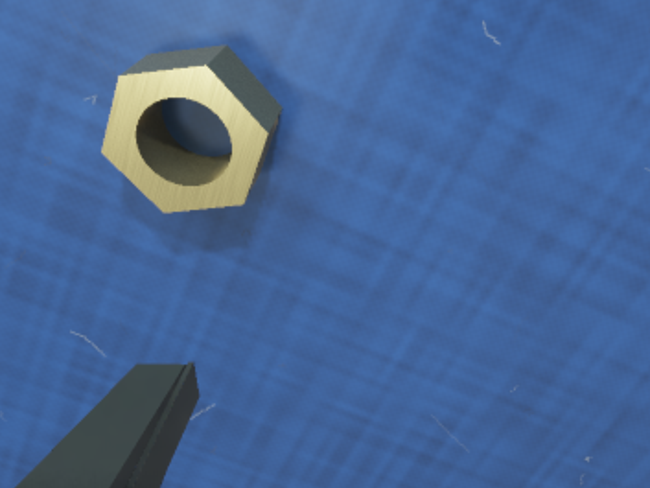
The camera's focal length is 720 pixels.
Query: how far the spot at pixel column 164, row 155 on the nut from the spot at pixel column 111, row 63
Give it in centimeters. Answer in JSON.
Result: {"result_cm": 3}
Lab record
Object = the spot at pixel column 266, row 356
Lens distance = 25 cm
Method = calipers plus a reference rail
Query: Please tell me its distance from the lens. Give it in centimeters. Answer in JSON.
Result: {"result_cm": 25}
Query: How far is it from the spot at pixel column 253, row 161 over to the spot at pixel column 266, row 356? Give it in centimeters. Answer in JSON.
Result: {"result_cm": 8}
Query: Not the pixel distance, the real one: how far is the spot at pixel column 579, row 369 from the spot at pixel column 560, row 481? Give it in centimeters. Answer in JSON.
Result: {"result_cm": 5}
